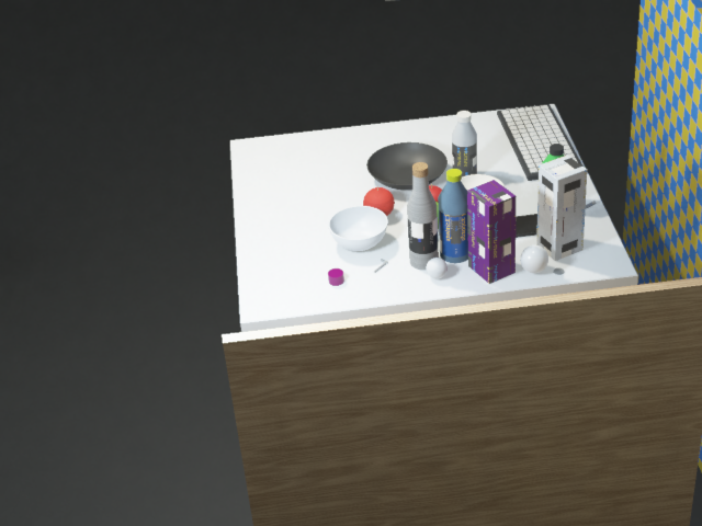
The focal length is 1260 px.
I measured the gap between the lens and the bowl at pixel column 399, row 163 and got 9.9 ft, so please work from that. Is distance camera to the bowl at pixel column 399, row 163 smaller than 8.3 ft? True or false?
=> False.
